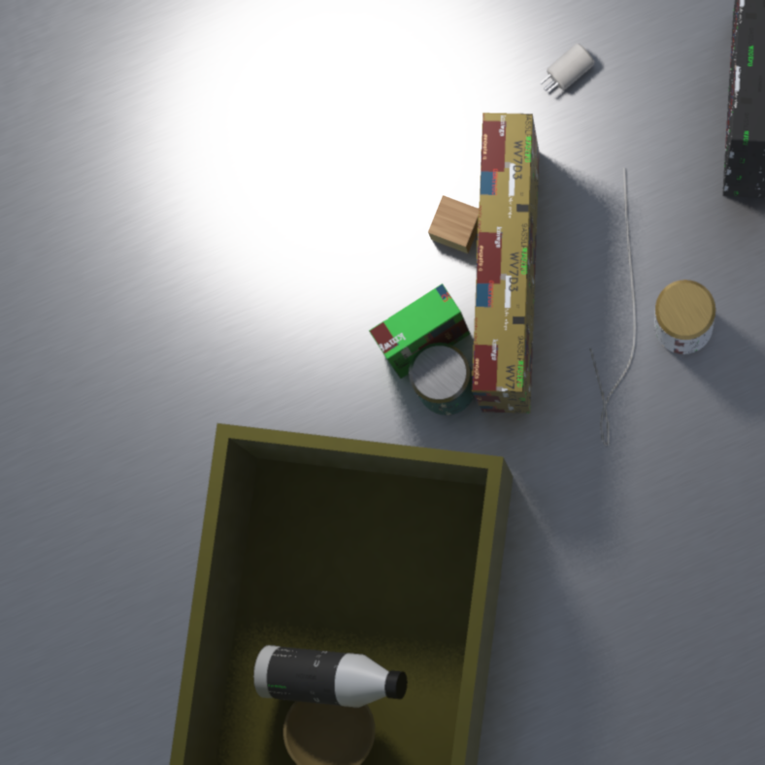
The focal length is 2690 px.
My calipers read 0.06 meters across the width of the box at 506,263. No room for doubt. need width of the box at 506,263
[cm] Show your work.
True span ≈ 6.0 cm, as given
Answer: 6.0 cm
